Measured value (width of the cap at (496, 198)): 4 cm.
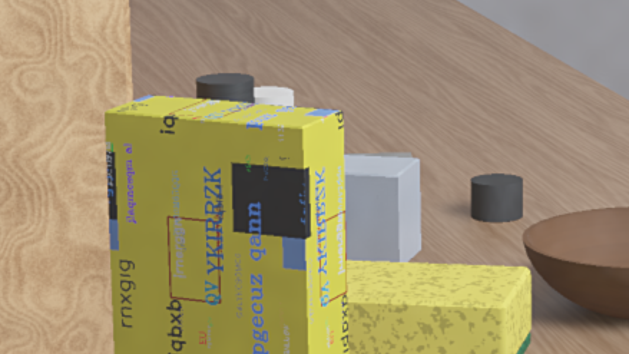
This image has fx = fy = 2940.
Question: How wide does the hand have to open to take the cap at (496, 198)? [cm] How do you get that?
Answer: Physical size = 4.0 cm (your figure)
There's nothing to calculate: the width is 4.0 cm.
